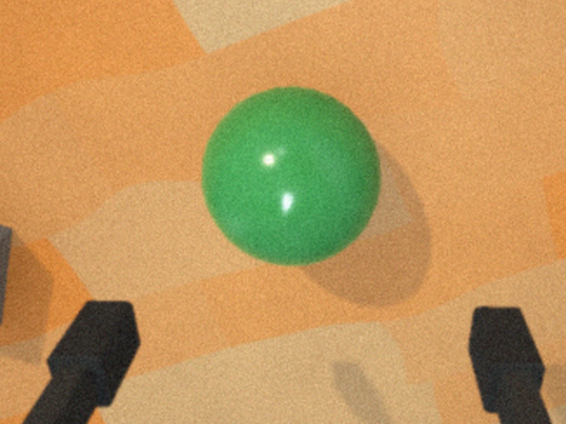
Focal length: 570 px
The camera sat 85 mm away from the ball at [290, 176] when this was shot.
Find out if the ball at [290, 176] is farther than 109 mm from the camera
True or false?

false

